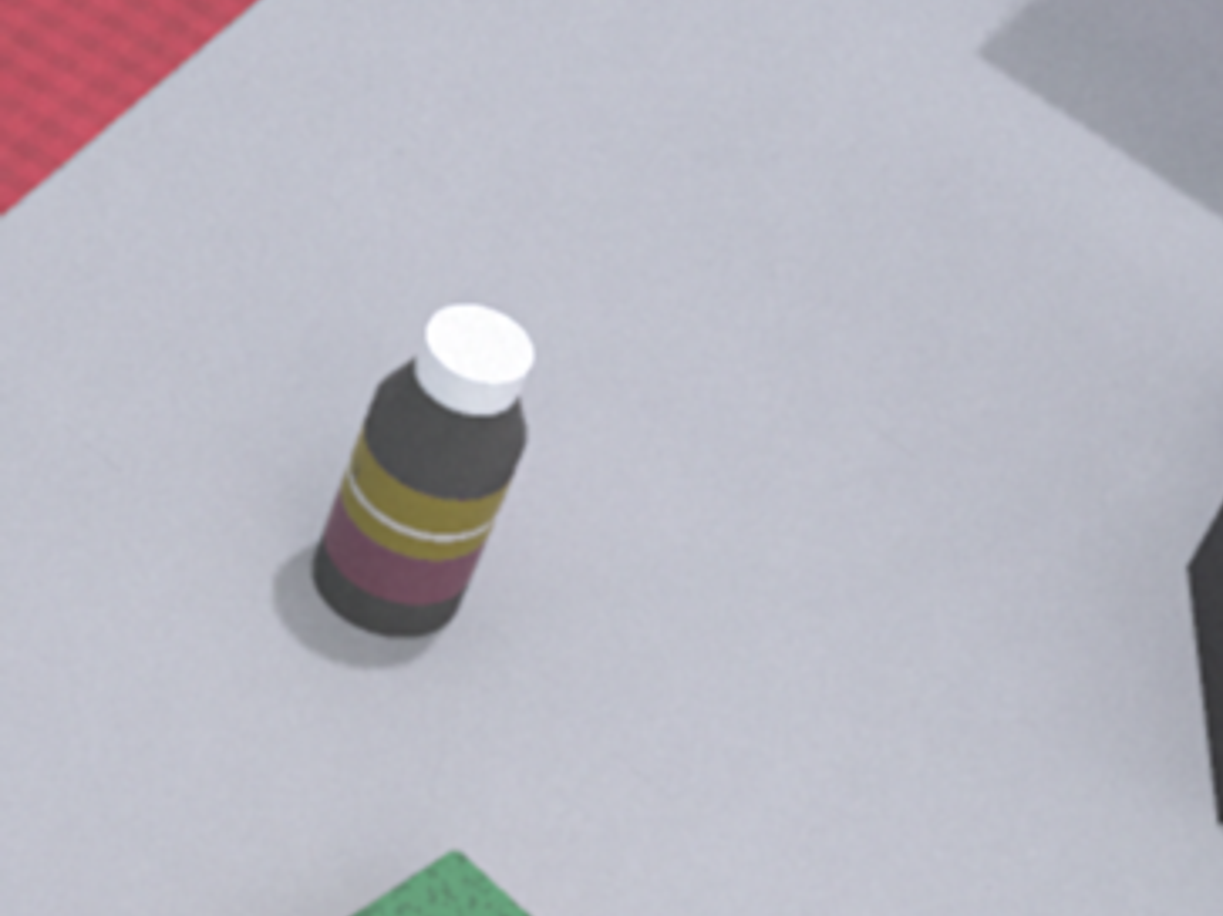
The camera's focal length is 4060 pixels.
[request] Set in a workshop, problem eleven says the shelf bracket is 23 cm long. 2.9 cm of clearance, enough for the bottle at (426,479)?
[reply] no
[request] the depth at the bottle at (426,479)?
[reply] about 113.5 cm
